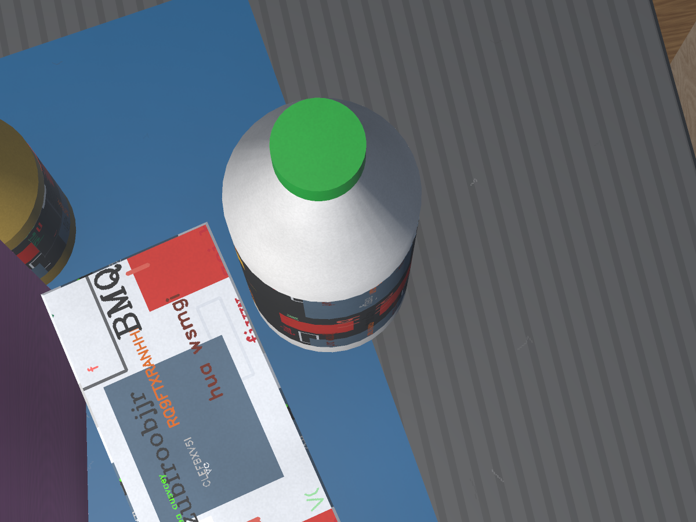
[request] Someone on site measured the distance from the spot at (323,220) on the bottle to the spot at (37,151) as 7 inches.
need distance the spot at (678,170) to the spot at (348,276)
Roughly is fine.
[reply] 7 inches.
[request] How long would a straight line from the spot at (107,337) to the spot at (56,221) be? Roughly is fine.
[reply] 6 inches.
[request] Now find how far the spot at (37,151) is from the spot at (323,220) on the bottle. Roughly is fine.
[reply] 7 inches.
